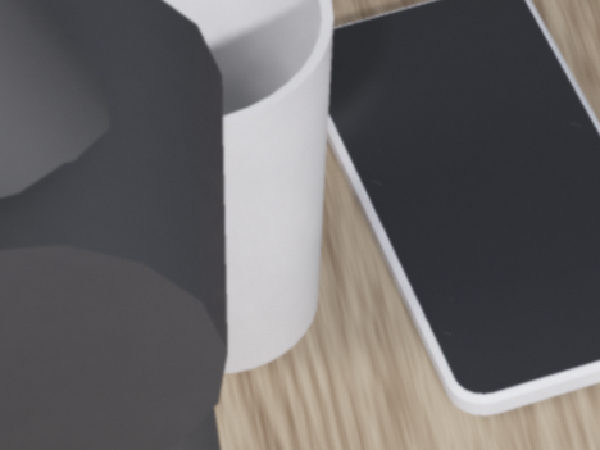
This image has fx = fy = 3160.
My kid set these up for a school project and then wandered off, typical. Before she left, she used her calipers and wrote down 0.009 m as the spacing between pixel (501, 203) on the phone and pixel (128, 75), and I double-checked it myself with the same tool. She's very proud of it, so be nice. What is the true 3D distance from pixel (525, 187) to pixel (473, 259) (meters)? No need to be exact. 0.03 m
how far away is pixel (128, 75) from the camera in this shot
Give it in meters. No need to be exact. 0.66 m
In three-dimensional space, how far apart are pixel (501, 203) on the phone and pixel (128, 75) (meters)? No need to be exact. I think there's been a mix-up: it looks like 0.27 m, not 0.009 m.
